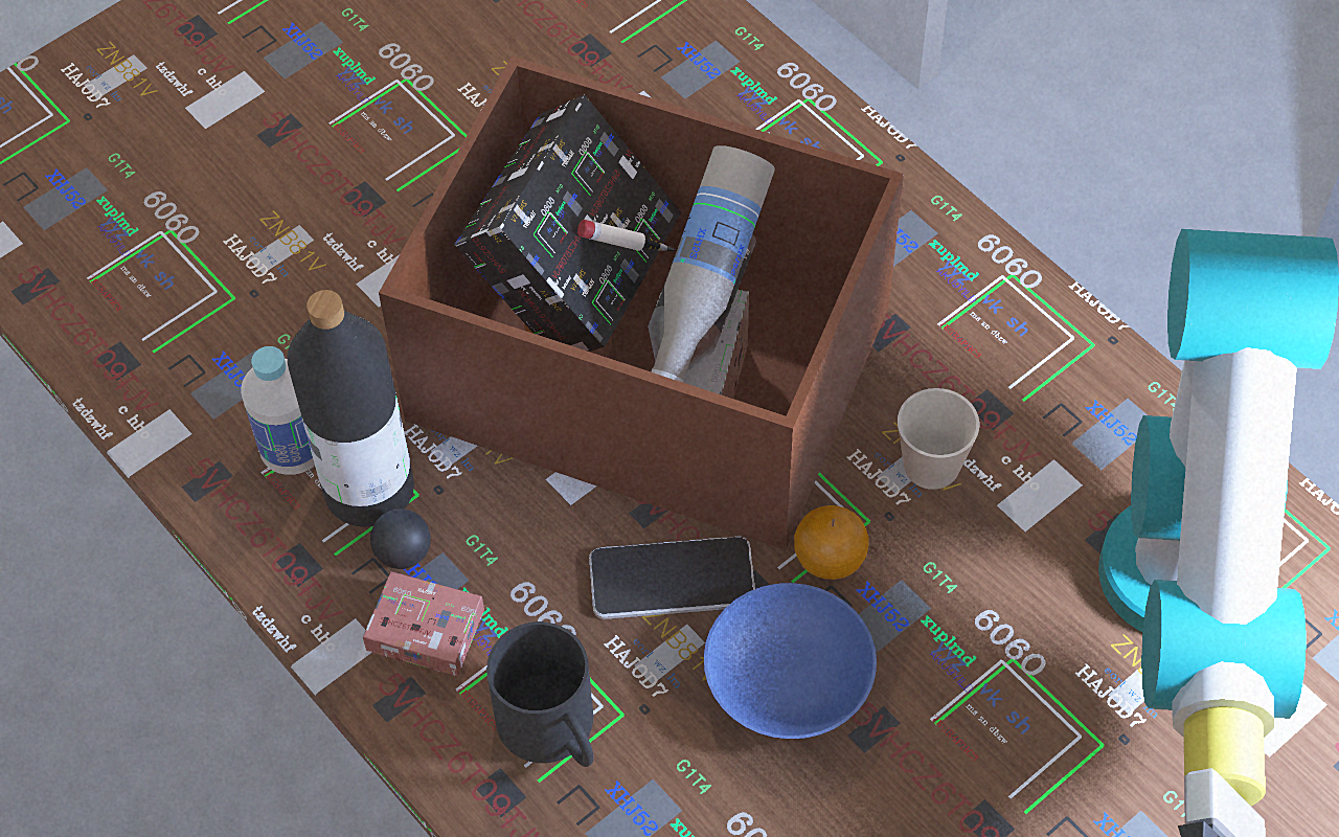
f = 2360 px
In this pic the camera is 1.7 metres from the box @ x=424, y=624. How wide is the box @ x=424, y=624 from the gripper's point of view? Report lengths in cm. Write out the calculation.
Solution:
Depth = 170.0 cm (from the question)
Opposite edges: (375, 609), (472, 637)
Apparent size = sqrt((472 - 375)^2 + (637 - 609)^2) = 101 px
Real size = depth * apparent size / focal length = 170.0 * 101 / 2360 = 7.3 cm
